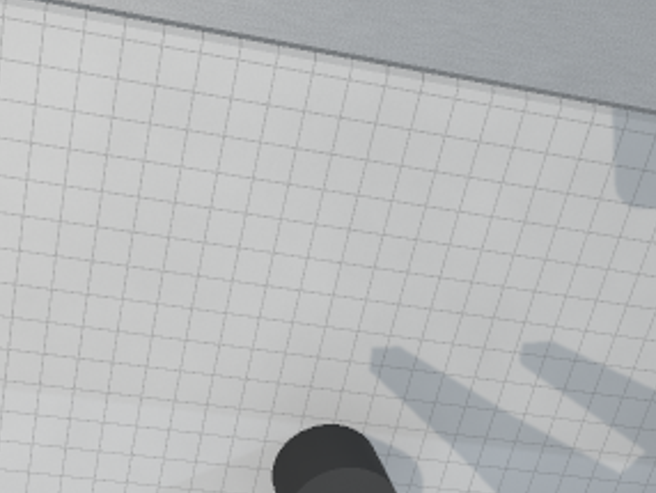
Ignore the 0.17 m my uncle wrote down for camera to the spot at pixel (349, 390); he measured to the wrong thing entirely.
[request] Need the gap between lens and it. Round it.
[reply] It's about 0.27 m away.
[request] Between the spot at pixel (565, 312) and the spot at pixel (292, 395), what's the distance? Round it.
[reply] About 0.09 m, straight-line.
